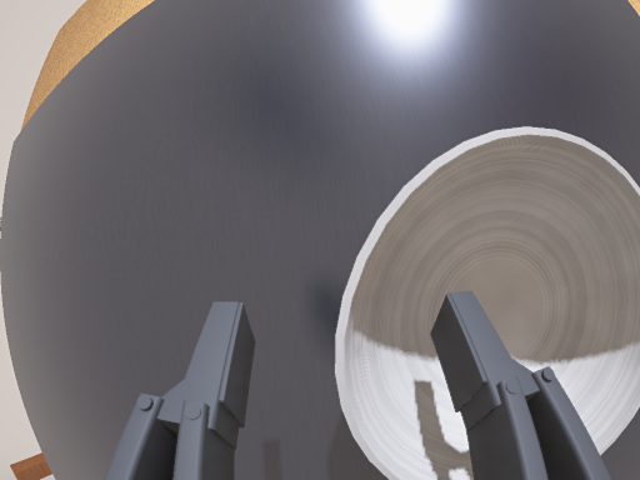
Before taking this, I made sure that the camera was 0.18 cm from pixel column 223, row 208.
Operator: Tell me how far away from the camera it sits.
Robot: I think there's been a mix-up: it looks like 0.176 m, not 0.18 cm.
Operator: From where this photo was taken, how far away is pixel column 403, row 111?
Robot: 0.151 m, roughly.
